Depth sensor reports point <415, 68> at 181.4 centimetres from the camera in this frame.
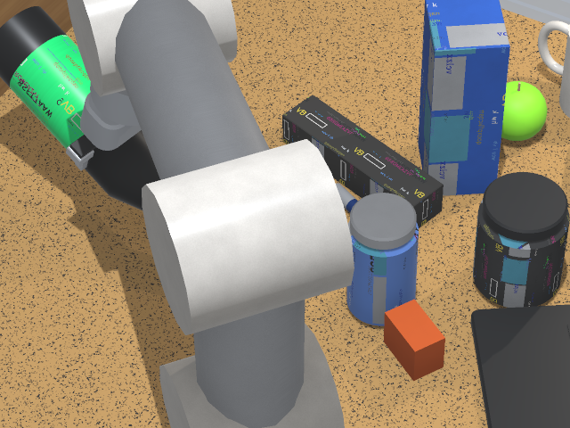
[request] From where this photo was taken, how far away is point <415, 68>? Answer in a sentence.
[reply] The stated value is 181.4 centimetres.
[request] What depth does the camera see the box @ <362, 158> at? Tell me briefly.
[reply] Depth: 166.6 centimetres.
